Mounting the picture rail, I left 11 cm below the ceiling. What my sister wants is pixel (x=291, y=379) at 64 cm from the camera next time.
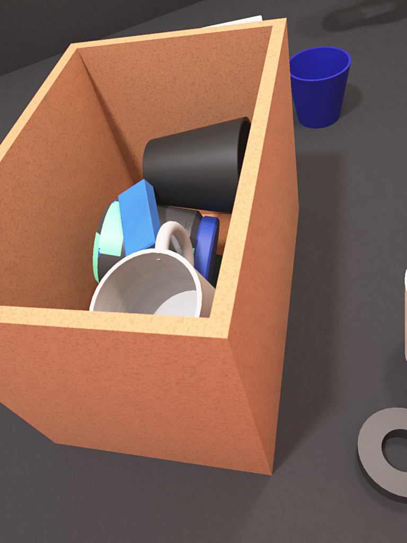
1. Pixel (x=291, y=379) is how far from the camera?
42.5 cm.
